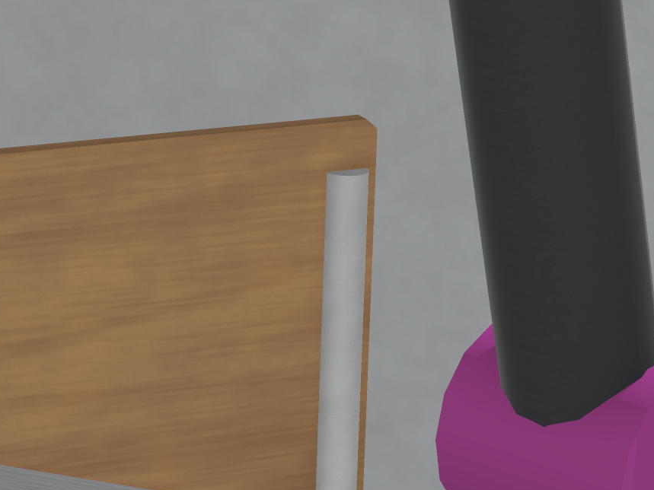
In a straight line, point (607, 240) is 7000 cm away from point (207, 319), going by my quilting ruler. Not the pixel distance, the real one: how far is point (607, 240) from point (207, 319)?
7000 cm can't be right. It looks like about 128 cm.
